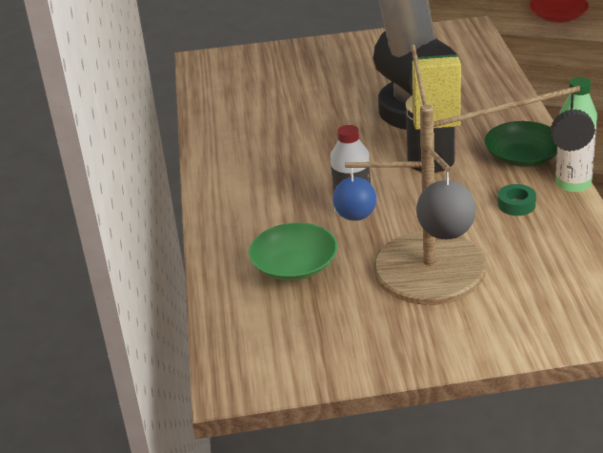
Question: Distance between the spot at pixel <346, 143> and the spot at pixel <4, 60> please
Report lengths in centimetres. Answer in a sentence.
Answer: My estimate is 298.7 centimeters.

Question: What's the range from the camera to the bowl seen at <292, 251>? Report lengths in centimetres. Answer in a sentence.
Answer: I'd say 154.2 centimeters.

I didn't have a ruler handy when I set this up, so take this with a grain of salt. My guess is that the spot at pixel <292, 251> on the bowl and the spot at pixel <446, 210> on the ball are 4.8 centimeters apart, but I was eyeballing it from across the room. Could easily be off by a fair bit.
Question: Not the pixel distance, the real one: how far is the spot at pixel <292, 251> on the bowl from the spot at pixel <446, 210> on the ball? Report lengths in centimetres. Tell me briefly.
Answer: Roughly 39.3 centimeters in a straight line.

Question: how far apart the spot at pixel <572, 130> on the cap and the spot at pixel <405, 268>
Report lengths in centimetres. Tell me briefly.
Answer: ~29.2 centimeters

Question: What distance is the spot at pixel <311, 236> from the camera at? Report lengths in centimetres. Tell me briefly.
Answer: Maybe 154.7 centimeters.

